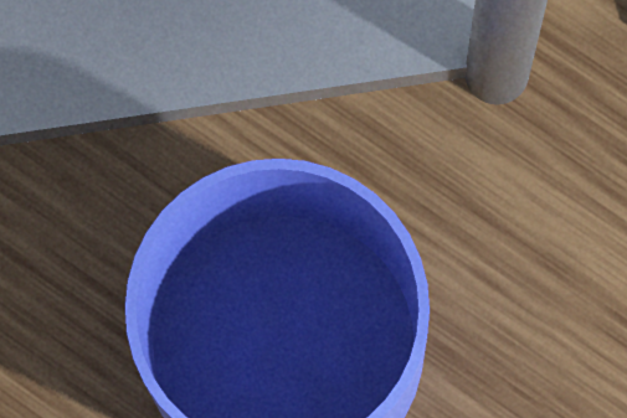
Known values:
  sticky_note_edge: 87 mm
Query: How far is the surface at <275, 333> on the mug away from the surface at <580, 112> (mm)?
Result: 117 mm.
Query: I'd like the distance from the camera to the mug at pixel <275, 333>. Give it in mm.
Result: 1157 mm.
